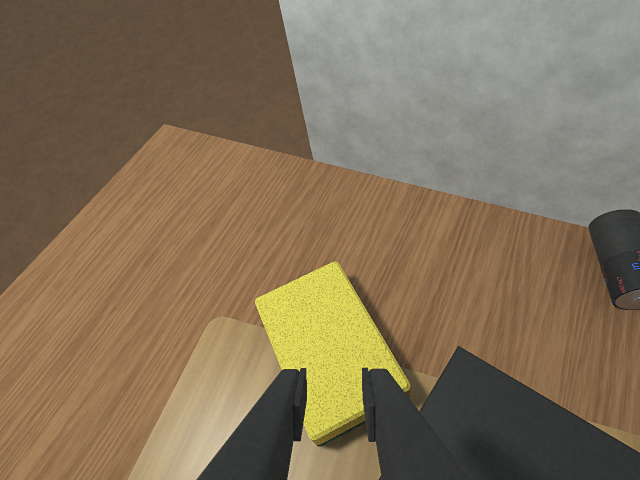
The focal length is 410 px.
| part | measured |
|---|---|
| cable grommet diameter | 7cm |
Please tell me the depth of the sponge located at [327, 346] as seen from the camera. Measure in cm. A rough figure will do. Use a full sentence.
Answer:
The range from the camera to the sponge located at [327, 346] is 26cm.
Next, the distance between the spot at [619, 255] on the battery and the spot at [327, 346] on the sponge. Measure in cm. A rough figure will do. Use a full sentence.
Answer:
Going straight from the spot at [619, 255] on the battery to the spot at [327, 346] on the sponge covers 20cm.
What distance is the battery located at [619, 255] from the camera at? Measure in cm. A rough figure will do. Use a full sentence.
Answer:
The depth of the battery located at [619, 255] is 27cm.
